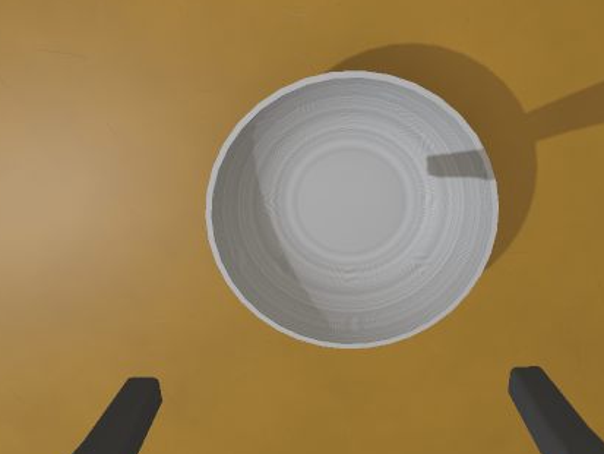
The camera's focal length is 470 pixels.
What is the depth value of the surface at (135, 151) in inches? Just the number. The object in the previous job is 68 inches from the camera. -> 10.8
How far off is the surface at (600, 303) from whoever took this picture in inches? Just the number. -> 11.2
